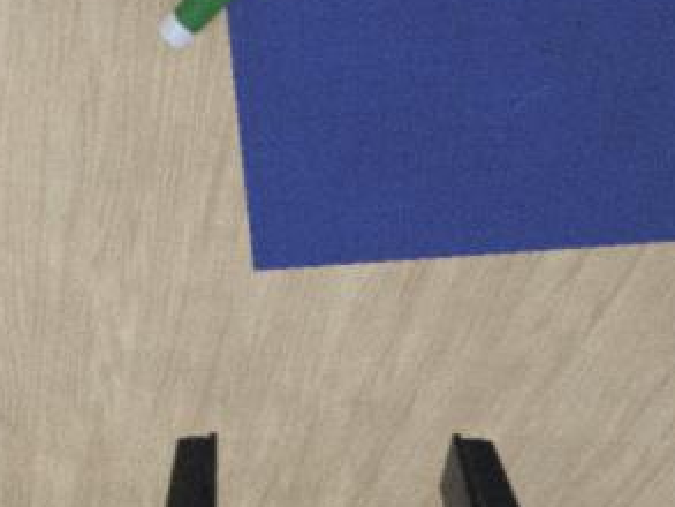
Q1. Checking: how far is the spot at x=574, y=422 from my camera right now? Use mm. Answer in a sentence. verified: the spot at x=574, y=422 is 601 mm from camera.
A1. I'll go with the given 601 mm.

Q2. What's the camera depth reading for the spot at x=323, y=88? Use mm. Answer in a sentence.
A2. The depth is 418 mm.

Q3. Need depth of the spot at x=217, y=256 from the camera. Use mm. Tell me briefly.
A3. Depth: 479 mm.

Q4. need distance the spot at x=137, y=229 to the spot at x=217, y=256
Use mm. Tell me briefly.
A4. 48 mm

